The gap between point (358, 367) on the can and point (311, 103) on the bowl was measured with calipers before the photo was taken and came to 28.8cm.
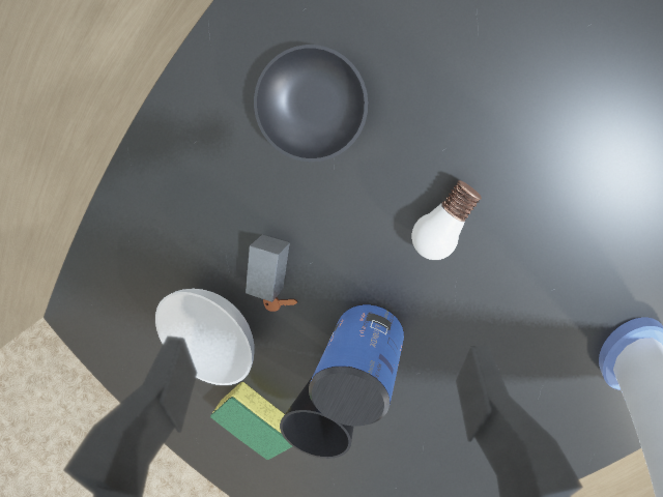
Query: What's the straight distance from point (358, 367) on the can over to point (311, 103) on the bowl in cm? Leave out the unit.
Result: 28.8
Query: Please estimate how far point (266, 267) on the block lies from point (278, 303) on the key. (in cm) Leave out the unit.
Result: 8.2
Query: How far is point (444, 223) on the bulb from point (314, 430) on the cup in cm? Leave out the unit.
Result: 34.1
